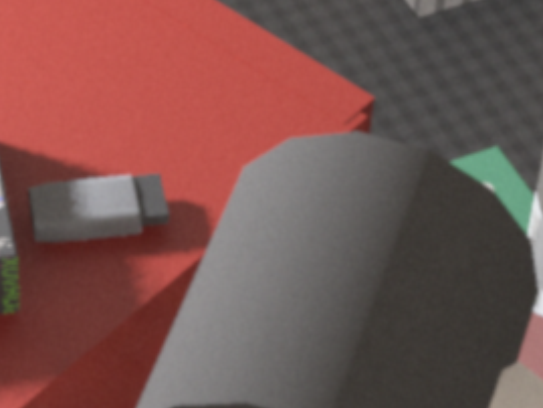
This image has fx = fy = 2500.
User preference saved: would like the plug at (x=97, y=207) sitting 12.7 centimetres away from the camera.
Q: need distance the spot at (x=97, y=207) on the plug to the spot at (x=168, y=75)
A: About 7.5 centimetres.
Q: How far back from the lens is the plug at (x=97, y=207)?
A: About 79.4 centimetres.
